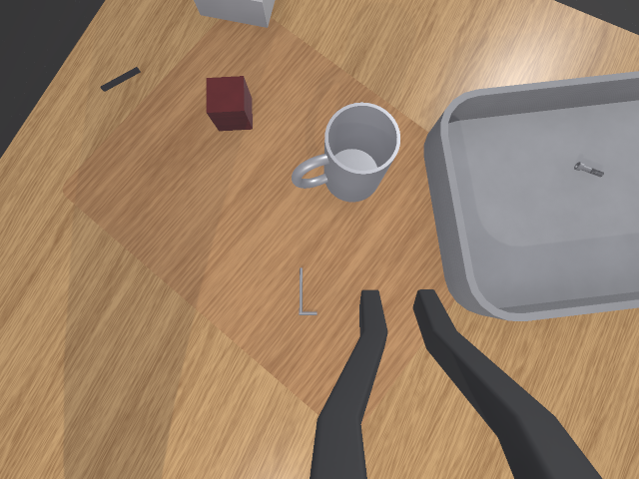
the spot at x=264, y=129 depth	14.5 in
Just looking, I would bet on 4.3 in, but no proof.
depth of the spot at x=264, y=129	14.5 in
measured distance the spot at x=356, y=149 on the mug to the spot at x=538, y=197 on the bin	8.4 in
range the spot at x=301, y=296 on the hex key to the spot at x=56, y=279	10.8 in
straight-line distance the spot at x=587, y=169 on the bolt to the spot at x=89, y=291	22.6 in
